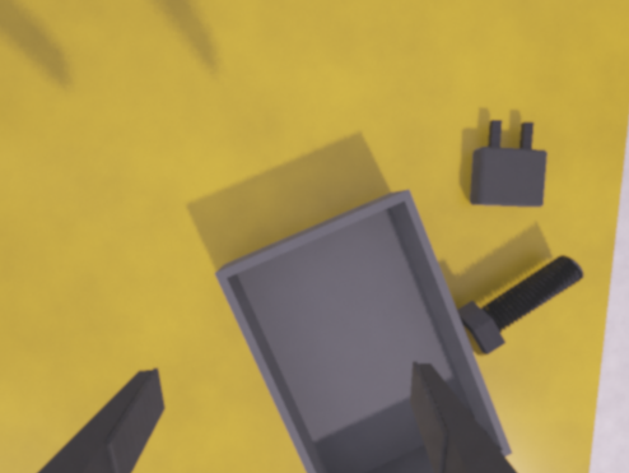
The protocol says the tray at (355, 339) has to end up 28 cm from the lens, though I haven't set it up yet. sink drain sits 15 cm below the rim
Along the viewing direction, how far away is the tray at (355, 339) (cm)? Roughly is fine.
24 cm
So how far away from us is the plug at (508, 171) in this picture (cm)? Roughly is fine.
23 cm
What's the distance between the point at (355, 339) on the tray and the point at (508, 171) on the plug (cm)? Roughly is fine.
15 cm
